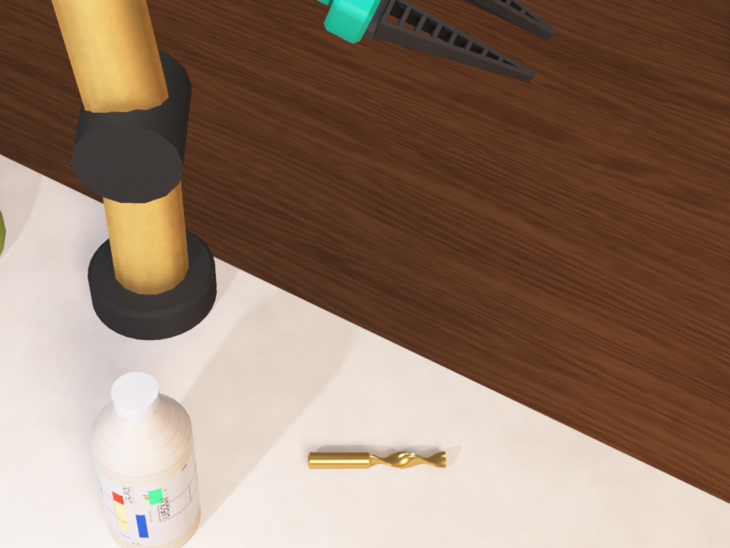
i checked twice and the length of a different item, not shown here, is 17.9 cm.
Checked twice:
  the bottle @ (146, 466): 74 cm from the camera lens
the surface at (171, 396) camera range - 88.5 cm
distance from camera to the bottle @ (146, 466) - 74 cm
